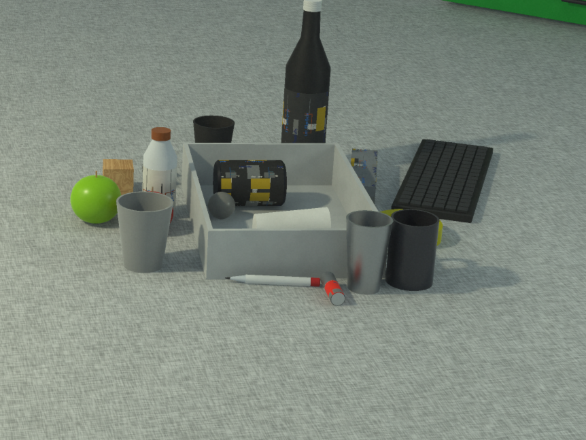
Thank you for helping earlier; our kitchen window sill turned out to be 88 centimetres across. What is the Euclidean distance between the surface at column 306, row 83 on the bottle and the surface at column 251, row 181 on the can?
Approx. 23 centimetres.
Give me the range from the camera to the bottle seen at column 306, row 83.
Approx. 242 centimetres.
